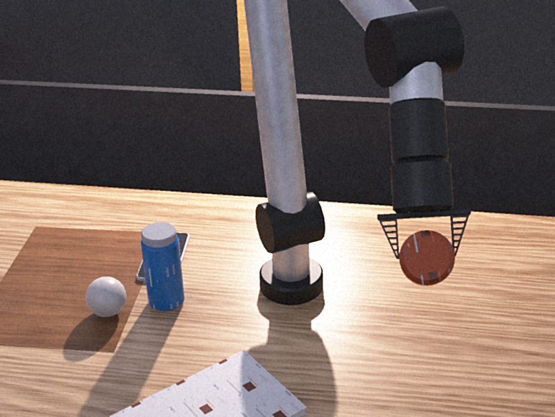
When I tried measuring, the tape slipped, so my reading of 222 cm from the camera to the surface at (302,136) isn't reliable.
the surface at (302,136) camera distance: 196.7 cm
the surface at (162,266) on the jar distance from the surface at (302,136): 58 cm
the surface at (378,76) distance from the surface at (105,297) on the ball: 62.9 cm
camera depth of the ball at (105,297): 150.6 cm
